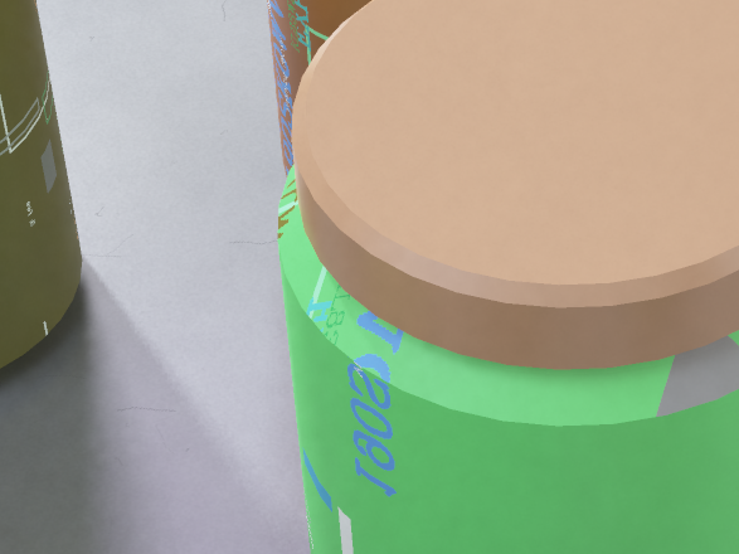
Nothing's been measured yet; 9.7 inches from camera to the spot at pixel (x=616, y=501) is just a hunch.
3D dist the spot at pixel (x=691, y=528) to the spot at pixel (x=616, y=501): 0.6 inches.
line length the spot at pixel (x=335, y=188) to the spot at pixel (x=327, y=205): 0.1 inches.
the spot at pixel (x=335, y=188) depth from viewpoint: 12.7 inches.
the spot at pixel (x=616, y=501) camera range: 12.9 inches.
